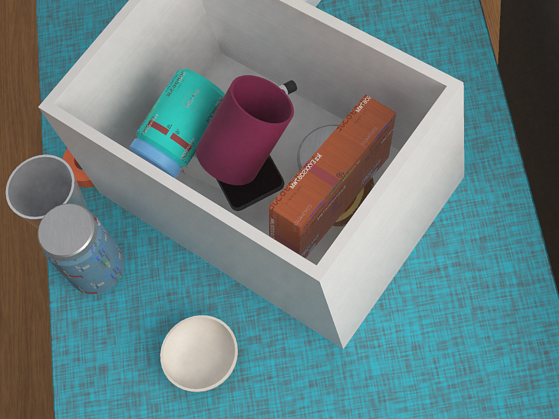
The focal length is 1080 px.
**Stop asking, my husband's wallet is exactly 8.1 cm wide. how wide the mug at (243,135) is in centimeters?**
Approximately 7.4 cm.

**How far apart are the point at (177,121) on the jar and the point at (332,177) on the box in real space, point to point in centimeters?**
Approximately 20.5 cm.

